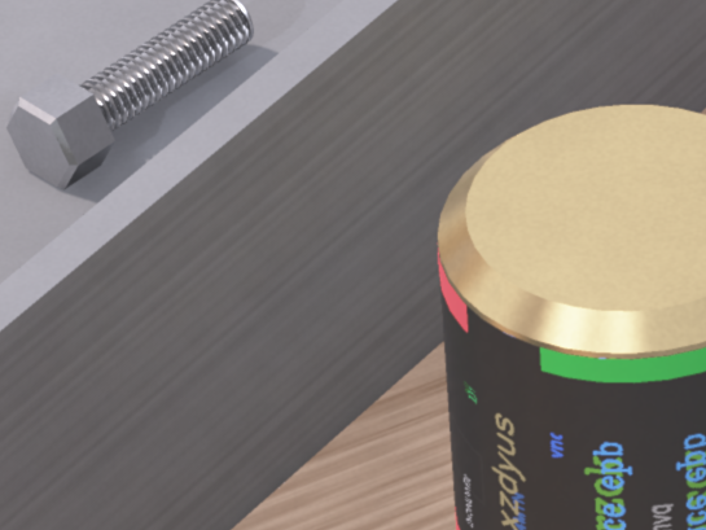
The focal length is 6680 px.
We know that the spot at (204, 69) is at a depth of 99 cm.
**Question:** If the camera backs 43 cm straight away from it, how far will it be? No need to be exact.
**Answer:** 142 cm

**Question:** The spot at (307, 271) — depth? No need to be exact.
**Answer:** approx. 91 cm

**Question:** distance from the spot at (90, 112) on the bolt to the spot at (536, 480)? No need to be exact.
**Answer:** approx. 20 cm

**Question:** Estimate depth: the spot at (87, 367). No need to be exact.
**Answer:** approx. 88 cm

